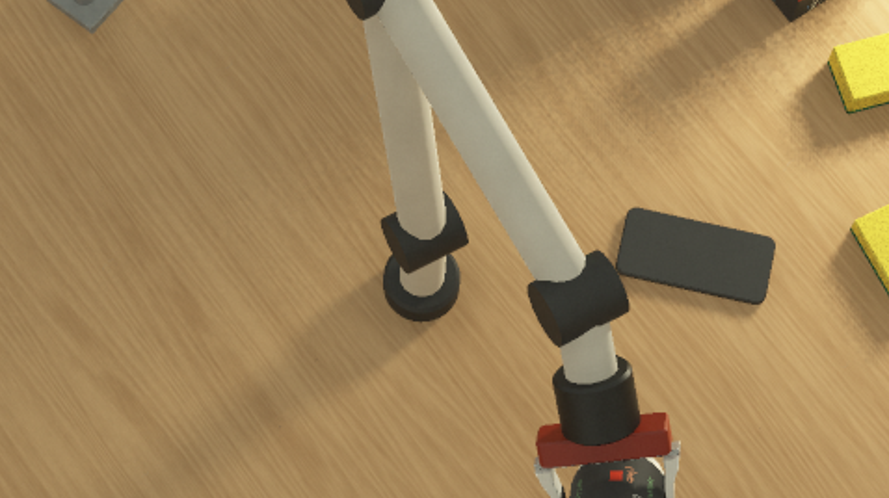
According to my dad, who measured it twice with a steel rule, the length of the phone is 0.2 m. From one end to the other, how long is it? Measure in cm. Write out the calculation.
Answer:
Actual span = 20.0 cm (as stated)
So the length is 20.0 cm.
